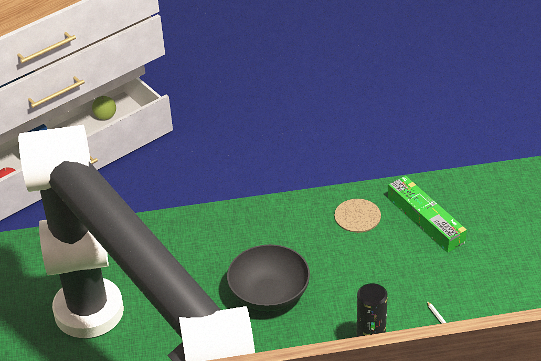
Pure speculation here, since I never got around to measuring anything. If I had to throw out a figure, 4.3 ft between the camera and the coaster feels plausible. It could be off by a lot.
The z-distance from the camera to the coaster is 7.9 ft.
